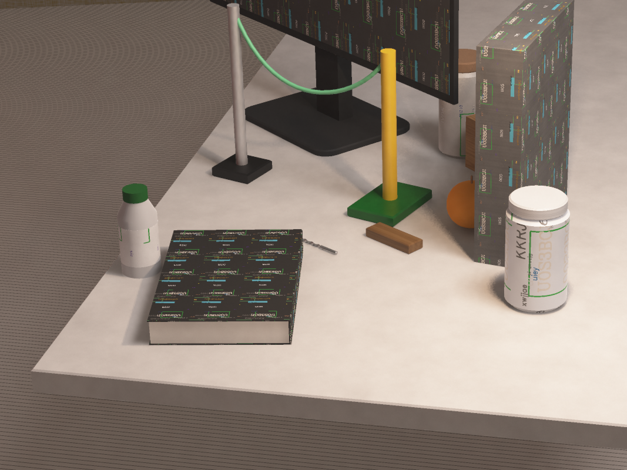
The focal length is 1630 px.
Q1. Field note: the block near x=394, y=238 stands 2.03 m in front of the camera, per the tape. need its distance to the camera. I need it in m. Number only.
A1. 2.03

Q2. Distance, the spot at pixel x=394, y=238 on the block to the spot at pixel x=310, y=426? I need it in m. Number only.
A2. 0.84

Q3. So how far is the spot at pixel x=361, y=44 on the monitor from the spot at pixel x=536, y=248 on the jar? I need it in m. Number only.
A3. 0.56

